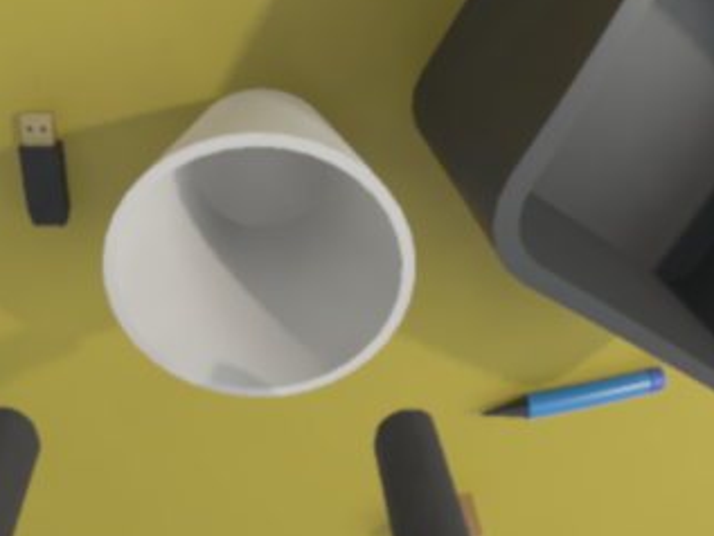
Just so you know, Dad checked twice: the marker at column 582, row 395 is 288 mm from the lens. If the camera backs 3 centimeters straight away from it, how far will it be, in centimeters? 31.8 centimeters.
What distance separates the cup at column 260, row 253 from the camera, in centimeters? 21.2 centimeters.
